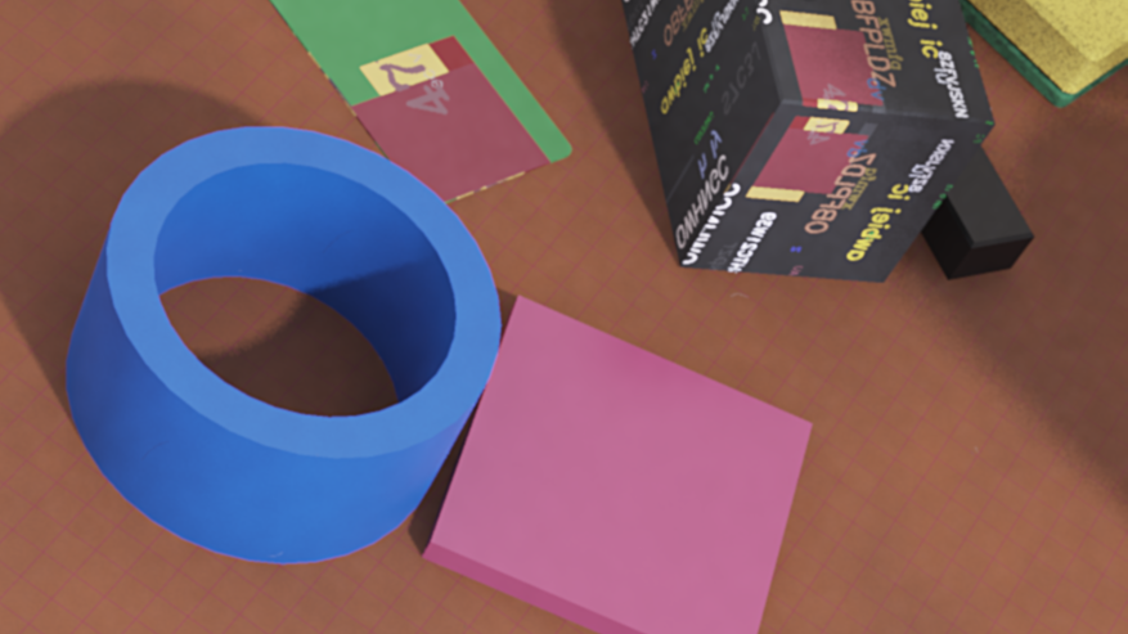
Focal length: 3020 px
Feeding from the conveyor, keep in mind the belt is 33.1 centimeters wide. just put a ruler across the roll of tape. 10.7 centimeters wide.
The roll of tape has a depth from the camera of 87.6 centimeters.
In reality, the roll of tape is 10.7 centimeters wide.
